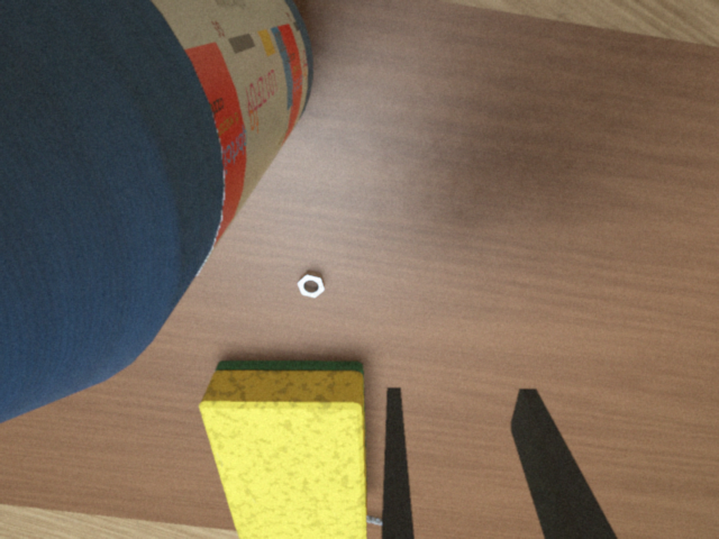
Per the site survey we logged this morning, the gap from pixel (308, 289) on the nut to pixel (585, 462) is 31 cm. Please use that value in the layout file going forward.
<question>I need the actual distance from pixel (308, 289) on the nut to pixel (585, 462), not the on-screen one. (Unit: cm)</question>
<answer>31 cm</answer>
